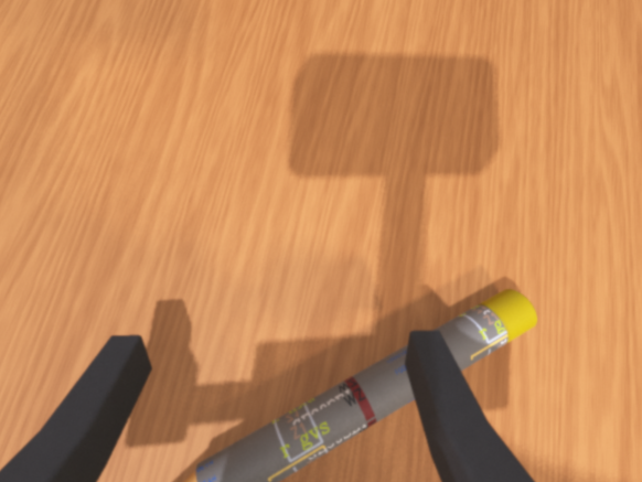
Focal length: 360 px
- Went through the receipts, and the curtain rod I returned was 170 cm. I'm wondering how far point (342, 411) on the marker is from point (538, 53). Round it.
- Around 18 cm.
